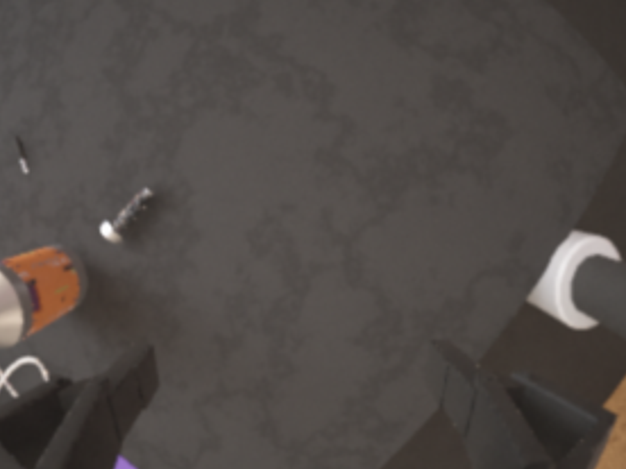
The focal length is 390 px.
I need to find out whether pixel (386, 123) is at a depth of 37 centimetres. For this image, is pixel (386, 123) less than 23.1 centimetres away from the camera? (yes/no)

no

